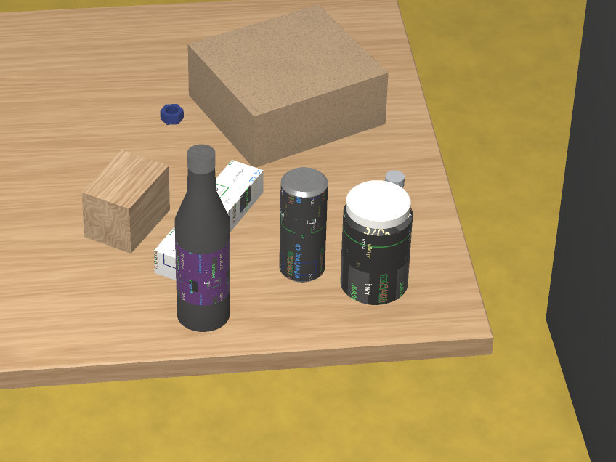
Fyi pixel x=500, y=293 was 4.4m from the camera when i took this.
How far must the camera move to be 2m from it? 2.4m
